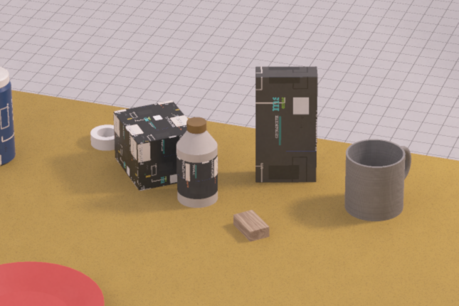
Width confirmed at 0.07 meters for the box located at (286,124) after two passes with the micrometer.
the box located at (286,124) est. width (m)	0.07
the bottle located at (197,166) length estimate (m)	0.1
